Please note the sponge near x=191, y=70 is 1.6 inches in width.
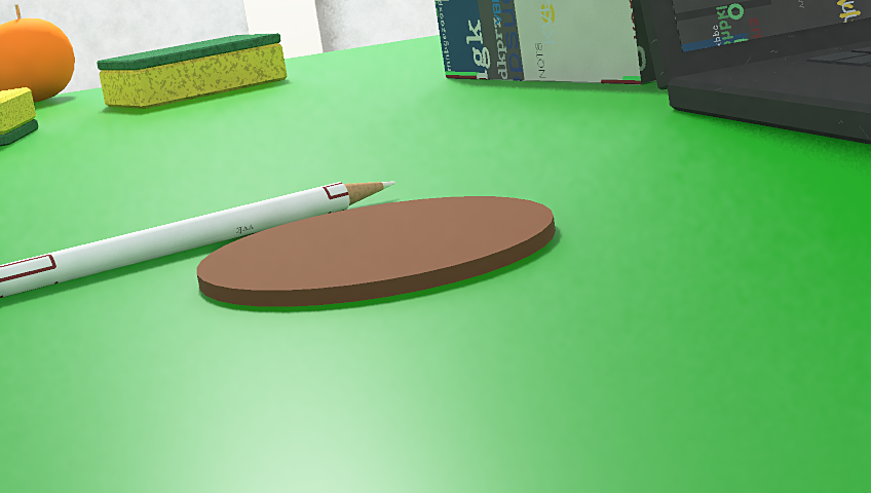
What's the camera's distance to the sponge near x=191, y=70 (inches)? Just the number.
42.5
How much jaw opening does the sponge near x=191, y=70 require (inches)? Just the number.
1.6
